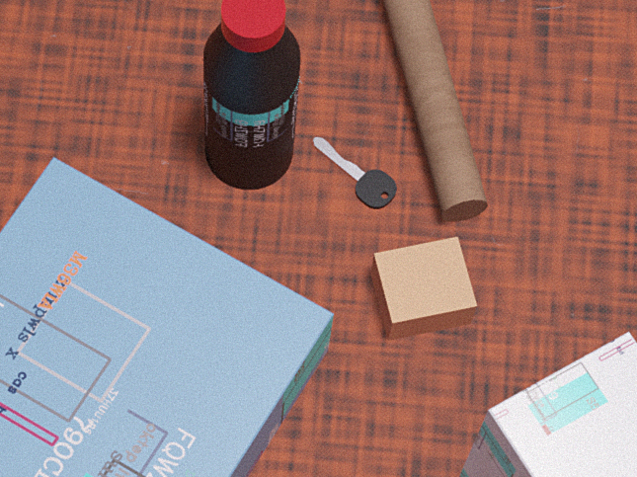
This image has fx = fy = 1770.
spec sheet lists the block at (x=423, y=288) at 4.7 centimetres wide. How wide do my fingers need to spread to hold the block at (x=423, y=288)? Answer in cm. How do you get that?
True size ~ 4.7 cm (your figure)
There's nothing to calculate: the width is 4.7 cm.
